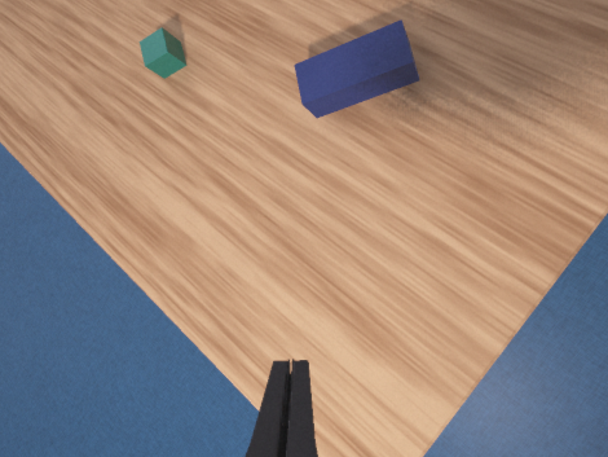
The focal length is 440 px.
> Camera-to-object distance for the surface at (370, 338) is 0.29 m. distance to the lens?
0.29 m.
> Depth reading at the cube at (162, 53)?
0.362 m.
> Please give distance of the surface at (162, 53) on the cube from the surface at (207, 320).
0.218 m.
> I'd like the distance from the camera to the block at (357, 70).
0.288 m.
